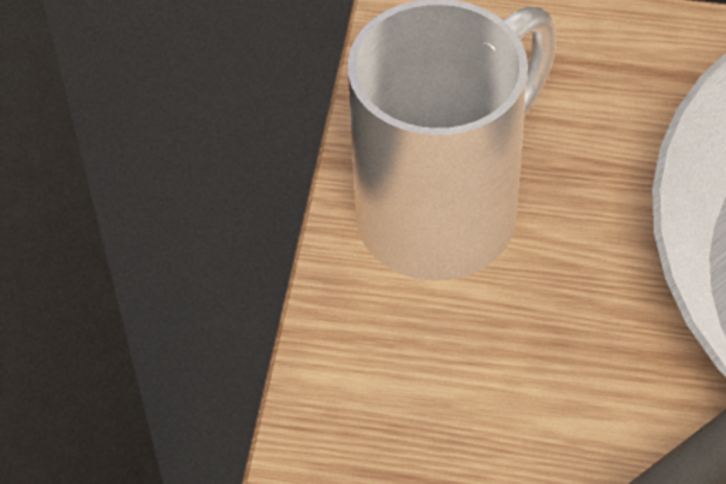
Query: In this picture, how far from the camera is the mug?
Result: Along the camera's viewing axis, the mug is 25.2 in out.
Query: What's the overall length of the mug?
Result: The longest visible dimension of the mug is 4.4 in.
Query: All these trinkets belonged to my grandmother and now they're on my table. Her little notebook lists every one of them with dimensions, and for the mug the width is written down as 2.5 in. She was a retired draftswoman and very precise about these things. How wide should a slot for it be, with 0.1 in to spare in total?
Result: That comes to 2.6 in.
